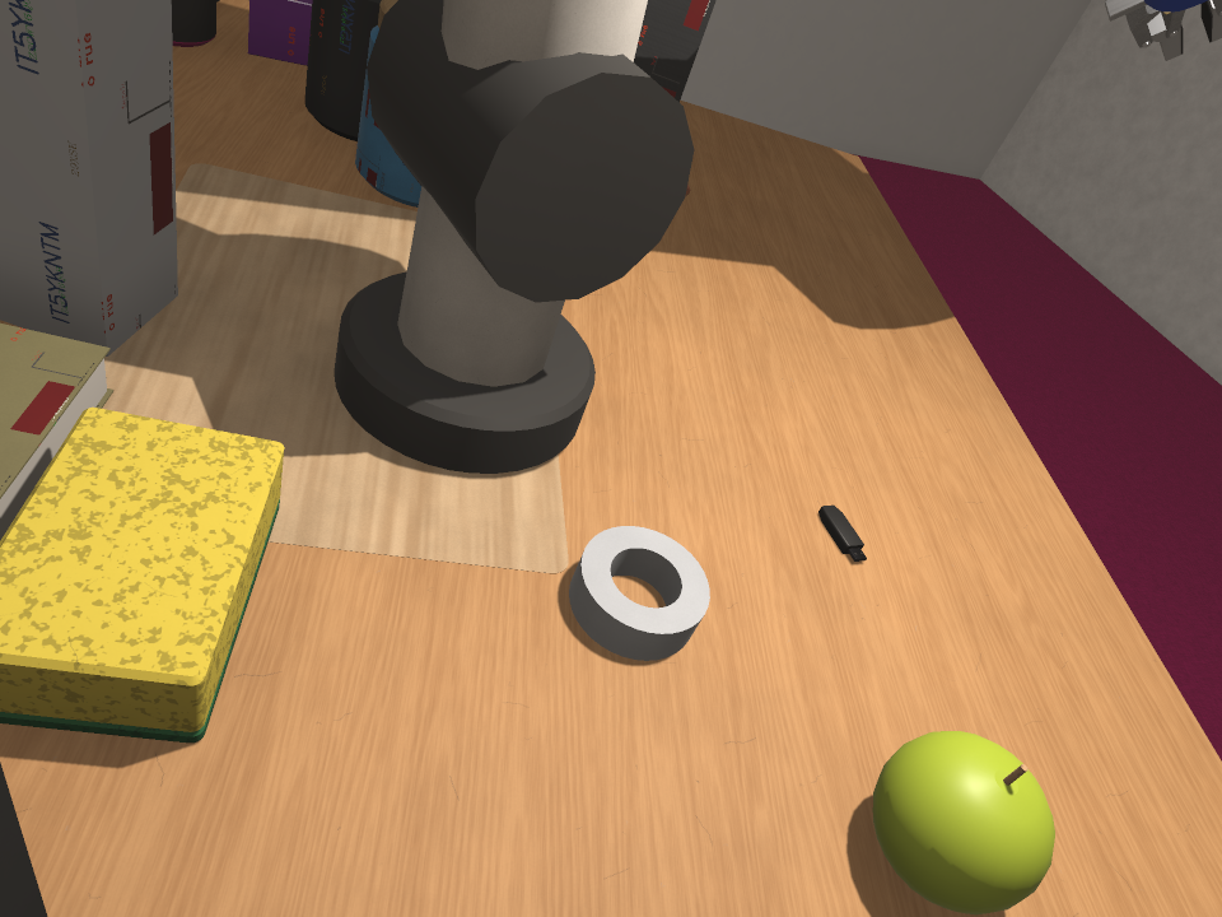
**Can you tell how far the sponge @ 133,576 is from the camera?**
27 cm

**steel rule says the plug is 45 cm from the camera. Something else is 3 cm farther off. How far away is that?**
48 cm

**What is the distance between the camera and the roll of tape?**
34.7 cm

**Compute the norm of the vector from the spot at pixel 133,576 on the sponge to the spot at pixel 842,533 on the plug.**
32.6 cm

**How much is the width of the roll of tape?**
5.6 cm

